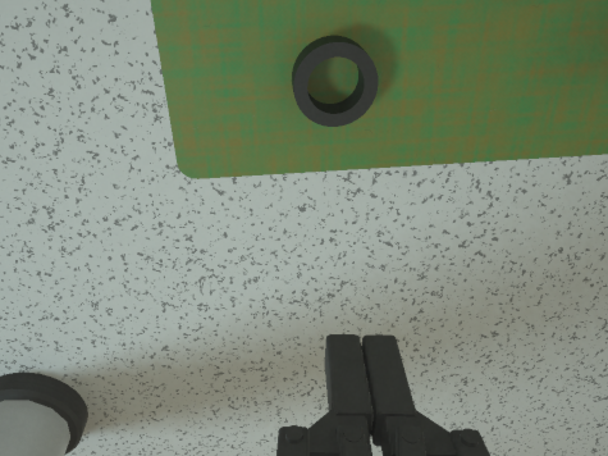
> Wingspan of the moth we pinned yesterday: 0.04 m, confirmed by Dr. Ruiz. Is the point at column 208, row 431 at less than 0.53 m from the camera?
yes
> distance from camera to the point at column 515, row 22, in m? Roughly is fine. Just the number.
0.29
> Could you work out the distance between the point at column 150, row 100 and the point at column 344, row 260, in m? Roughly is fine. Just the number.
0.17
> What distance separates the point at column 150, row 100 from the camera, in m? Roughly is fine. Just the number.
0.3
